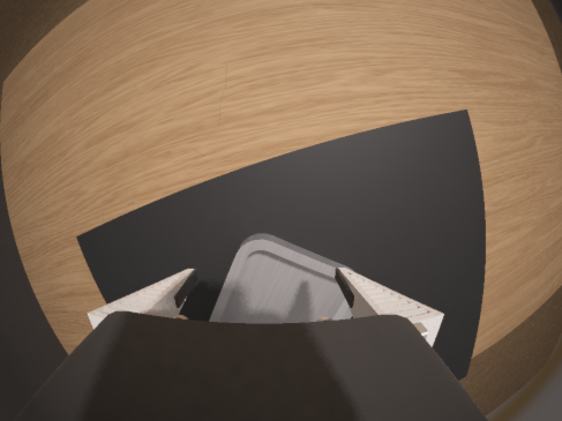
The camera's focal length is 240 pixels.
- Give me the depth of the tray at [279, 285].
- About 174 millimeters from the camera.
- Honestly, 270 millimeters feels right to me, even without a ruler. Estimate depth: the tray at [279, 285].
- I'd say 174 millimeters.
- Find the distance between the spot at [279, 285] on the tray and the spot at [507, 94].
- The distance is about 309 millimeters.
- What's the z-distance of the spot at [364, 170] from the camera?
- Maybe 162 millimeters.
